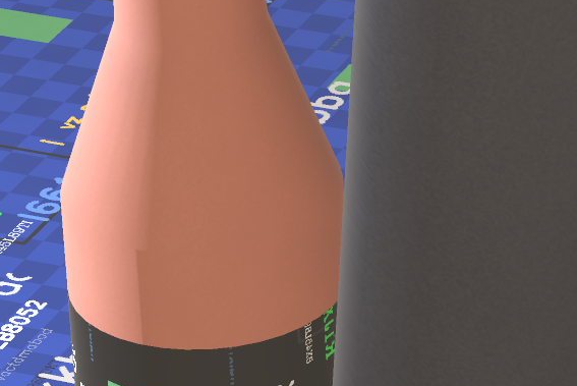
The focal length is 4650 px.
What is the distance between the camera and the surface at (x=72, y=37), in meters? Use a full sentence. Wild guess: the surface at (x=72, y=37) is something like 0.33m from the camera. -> The depth of the surface at (x=72, y=37) is 2.967m.
